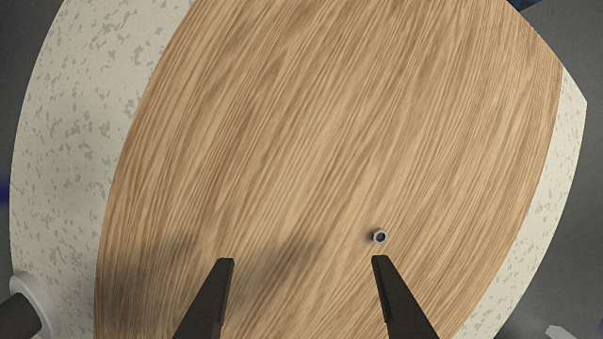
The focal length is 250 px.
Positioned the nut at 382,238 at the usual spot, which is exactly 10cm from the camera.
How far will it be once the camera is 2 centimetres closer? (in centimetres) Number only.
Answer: 8
